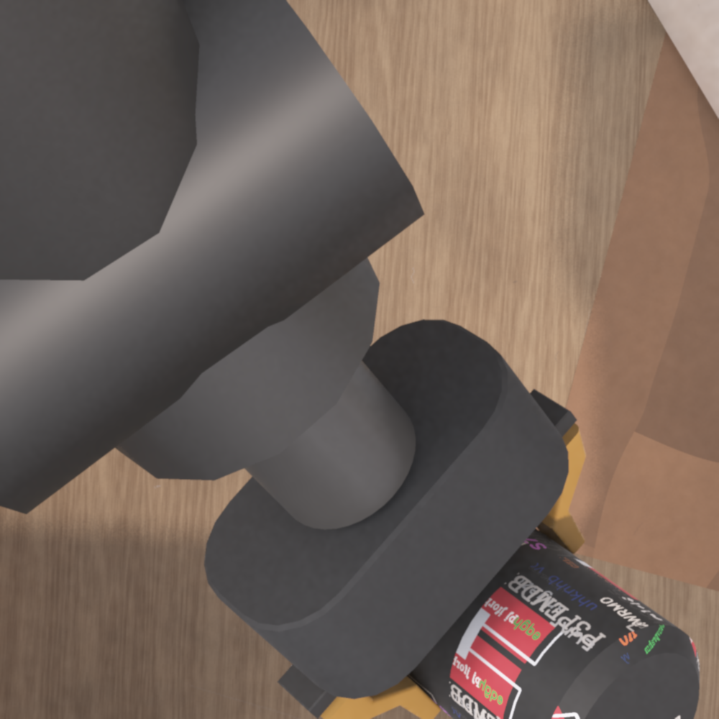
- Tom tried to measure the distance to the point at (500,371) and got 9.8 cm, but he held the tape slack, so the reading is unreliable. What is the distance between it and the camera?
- 52.2 cm.
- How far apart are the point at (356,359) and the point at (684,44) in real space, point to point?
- 40.8 cm.
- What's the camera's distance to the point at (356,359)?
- 45.8 cm.
